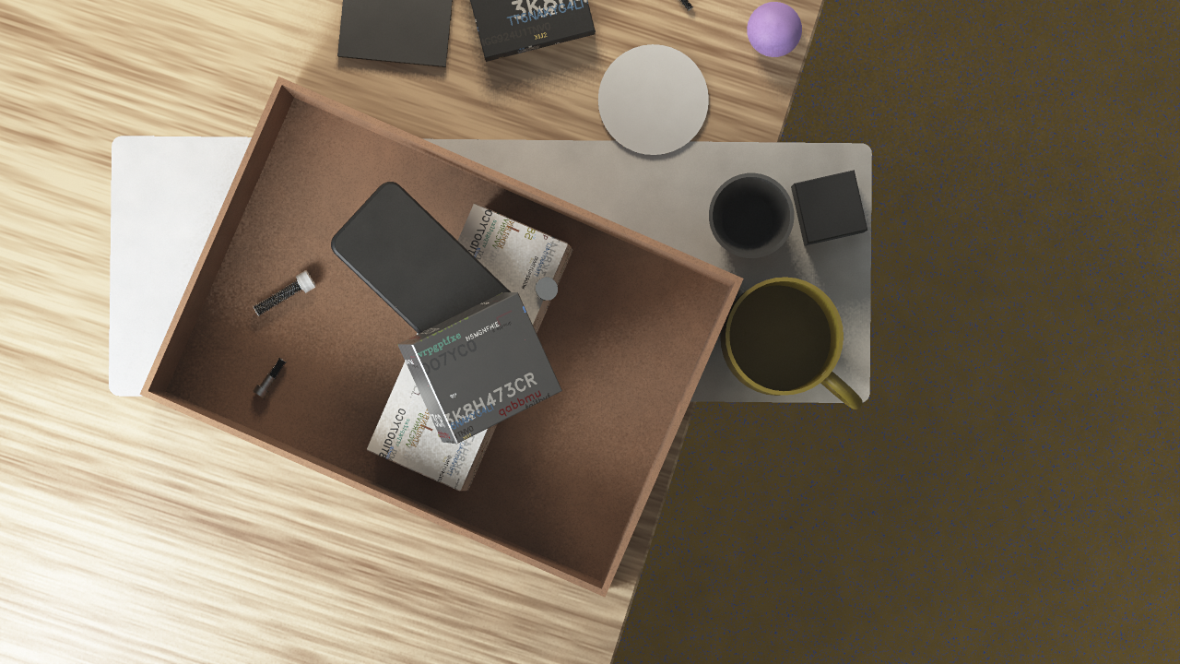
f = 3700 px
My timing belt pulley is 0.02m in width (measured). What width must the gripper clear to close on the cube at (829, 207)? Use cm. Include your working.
Depth: about 284.4 cm
Opposite edges: (798, 214), (860, 201)
Span in the image = sqrt((860 - 798)^2 + (214 - 201)^2) = 63 px
True span = depth * span in the image / focal length = 284.4 * 63 / 3700 = 4.8 cm
